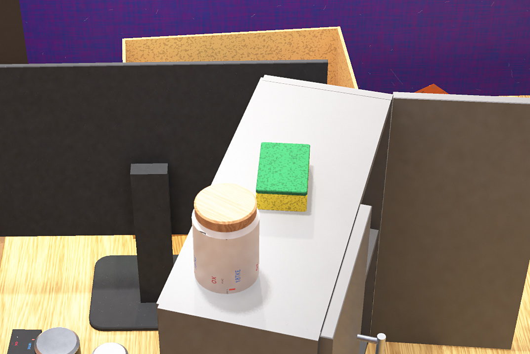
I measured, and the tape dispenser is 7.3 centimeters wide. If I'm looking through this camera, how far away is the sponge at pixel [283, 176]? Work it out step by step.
True size ≈ 6.0 cm
Edges: (257, 175), (308, 178)
Size in pixels = √((308 - 257)² + (178 - 175)²) = 51 px
Focal length ≈ 1160 px
Depth = focal length · true size / size in pixels = 1160 · 6.0 / 51 = 136.5 cm
